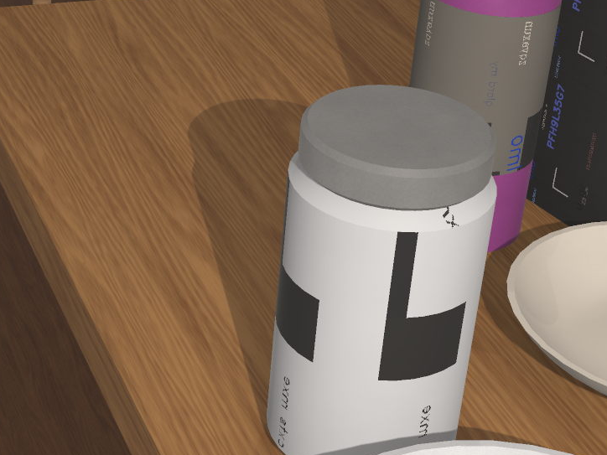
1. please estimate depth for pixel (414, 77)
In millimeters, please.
~661 millimetres
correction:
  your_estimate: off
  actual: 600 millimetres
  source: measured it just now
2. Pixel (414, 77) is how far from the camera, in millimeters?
600 millimetres
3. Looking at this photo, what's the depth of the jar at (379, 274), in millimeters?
~439 millimetres
